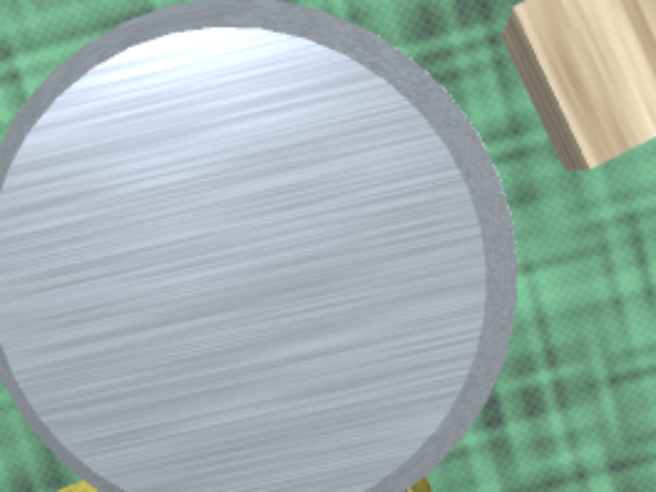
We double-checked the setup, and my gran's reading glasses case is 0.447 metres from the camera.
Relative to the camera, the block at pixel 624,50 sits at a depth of 0.168 metres.
